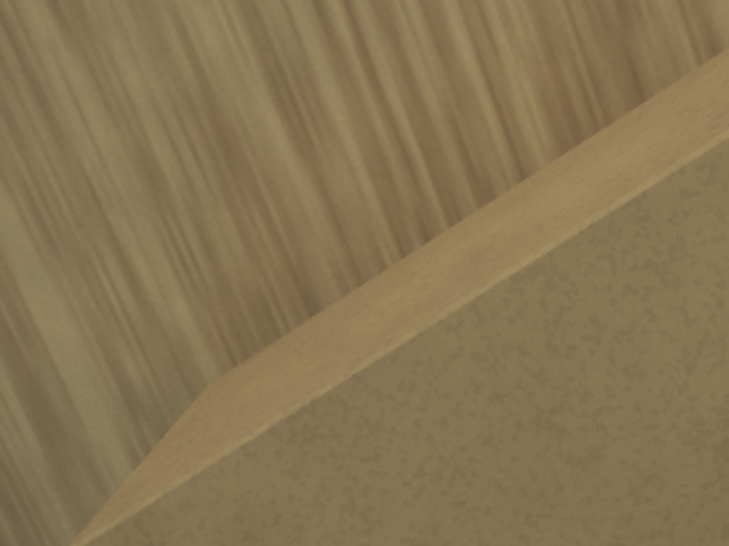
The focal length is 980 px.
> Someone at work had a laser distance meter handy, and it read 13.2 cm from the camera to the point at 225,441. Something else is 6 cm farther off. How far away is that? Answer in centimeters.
19.2 cm
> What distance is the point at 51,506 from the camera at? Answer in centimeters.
roughly 21.8 cm
